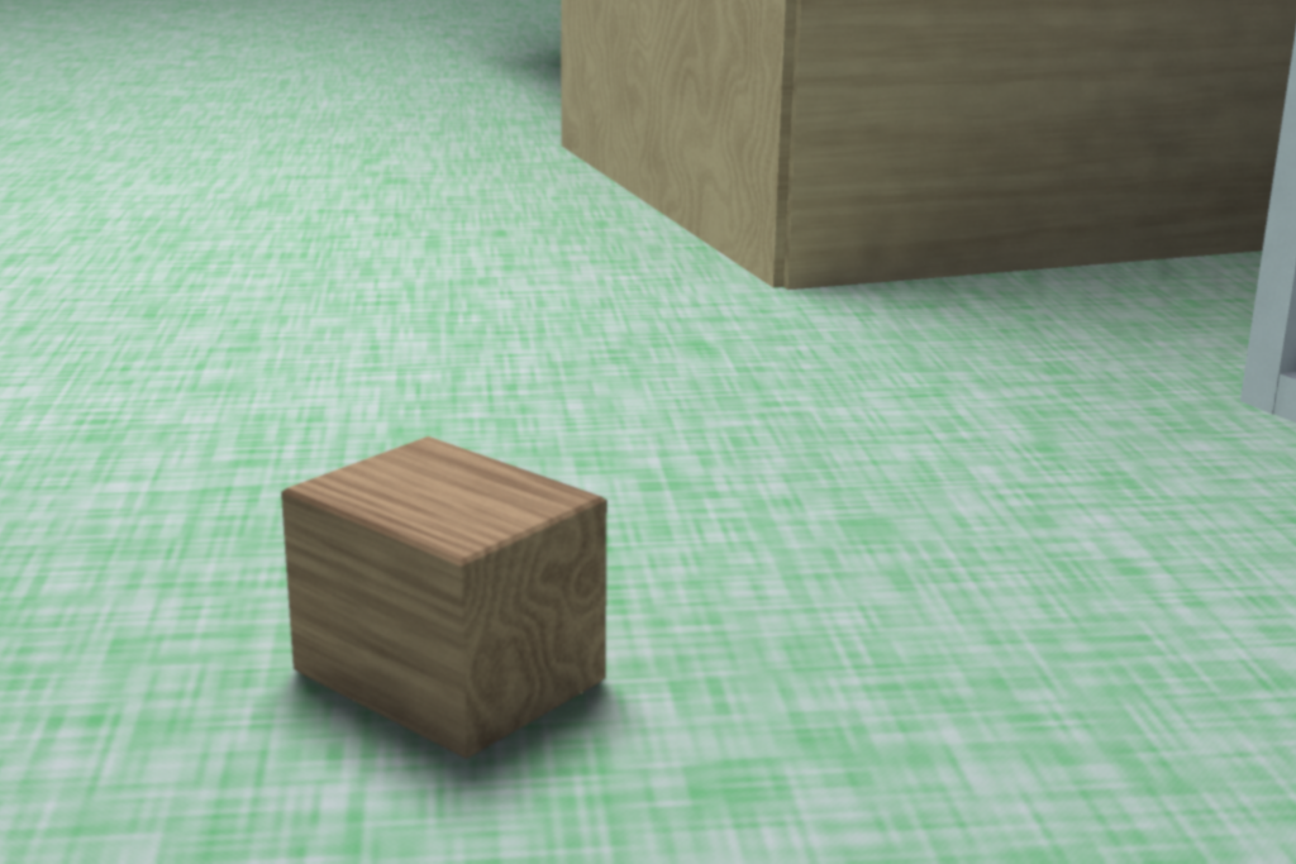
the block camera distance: 24.4 cm
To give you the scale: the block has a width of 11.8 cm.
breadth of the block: 11.8 cm
